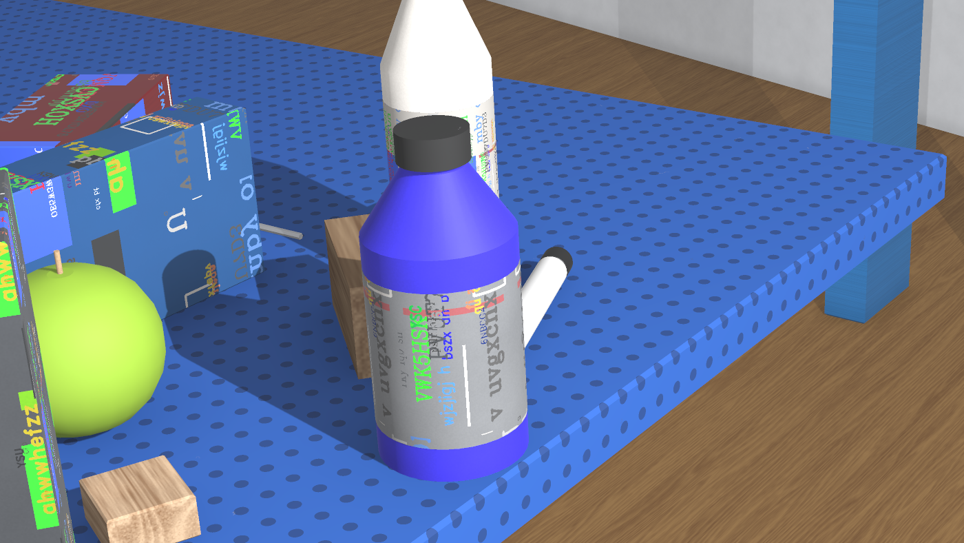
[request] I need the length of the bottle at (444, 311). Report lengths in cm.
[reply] 14.8 centimetres
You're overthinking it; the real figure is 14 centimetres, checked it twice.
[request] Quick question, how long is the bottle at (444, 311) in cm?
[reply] 14 centimetres
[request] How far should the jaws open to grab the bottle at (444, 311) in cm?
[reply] 5.9 centimetres
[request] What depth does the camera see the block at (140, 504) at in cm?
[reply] 60.3 centimetres
